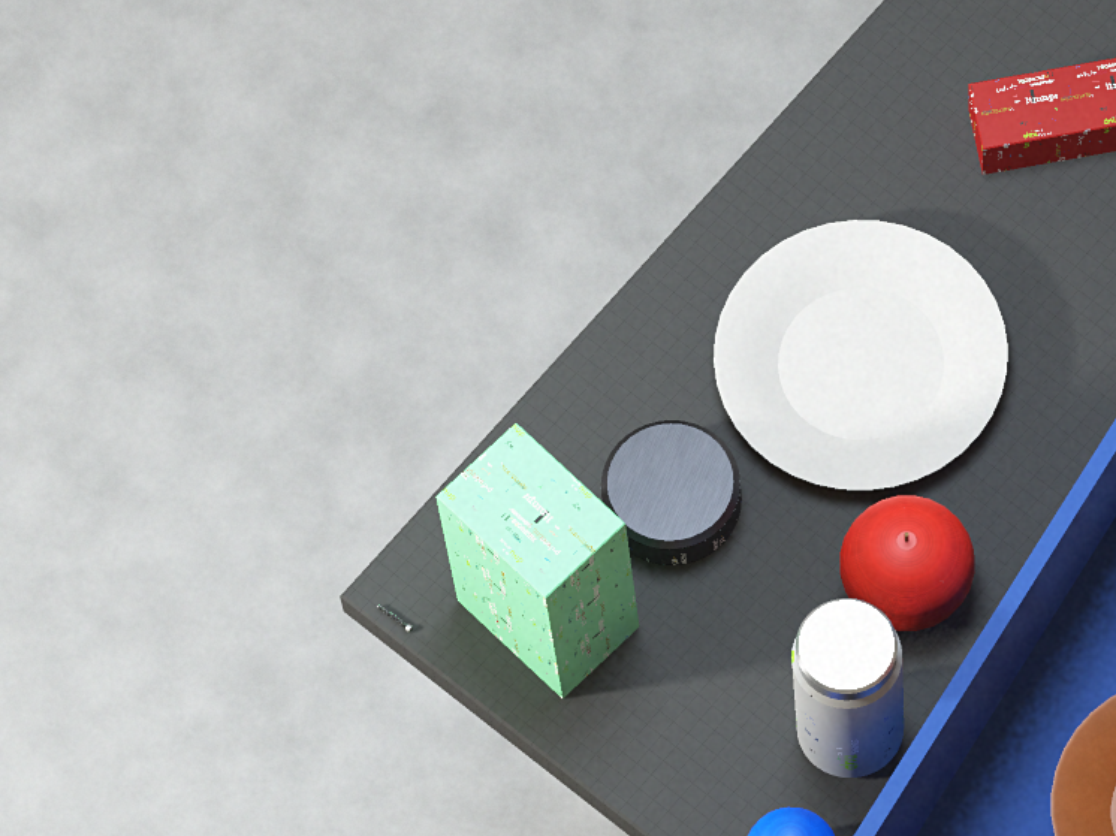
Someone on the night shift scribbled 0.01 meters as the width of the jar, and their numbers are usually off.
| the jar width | 0.06 meters |
